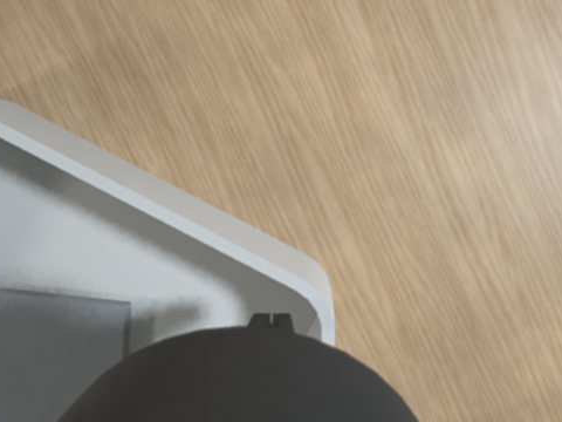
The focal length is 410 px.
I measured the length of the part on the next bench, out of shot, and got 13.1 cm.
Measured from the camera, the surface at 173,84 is 20.5 cm away.
